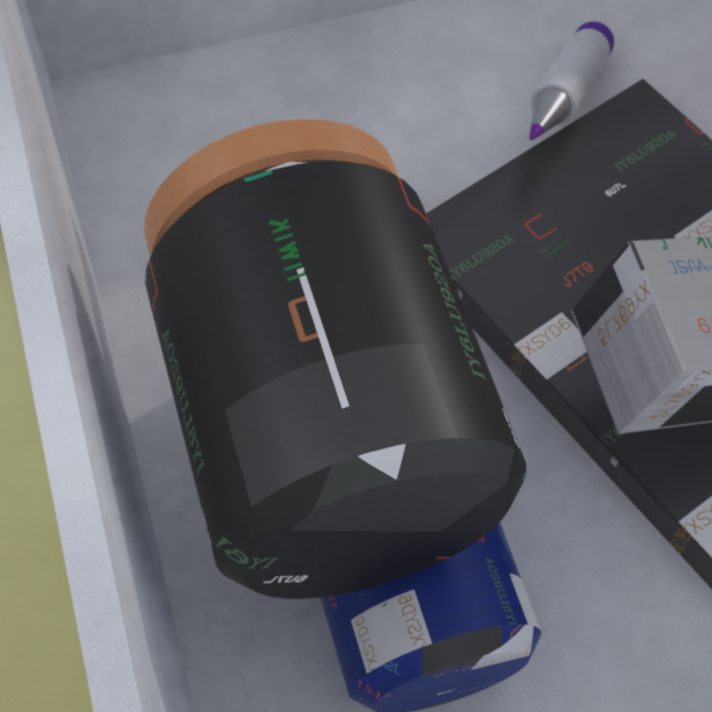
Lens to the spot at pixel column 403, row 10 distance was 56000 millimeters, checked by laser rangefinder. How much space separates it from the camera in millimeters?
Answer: Roughly 538 millimeters. The 56000 millimeters figure must have the wrong number or unit.
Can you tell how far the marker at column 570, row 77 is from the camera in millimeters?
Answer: About 473 millimeters
